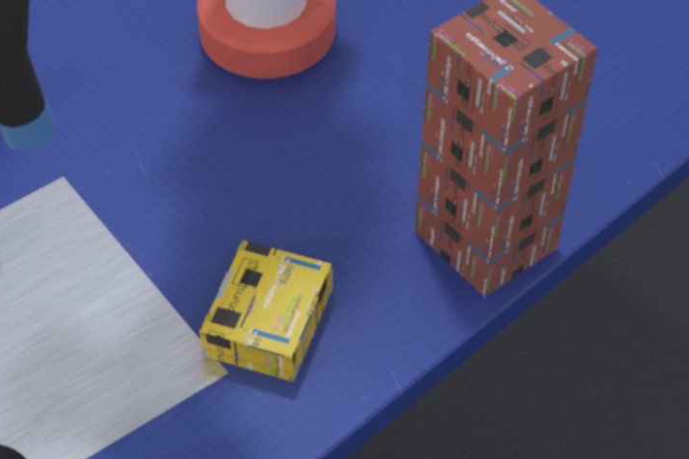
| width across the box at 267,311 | 6.9 cm |
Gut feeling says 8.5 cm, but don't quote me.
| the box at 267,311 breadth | 6.9 cm |
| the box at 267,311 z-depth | 99.2 cm |
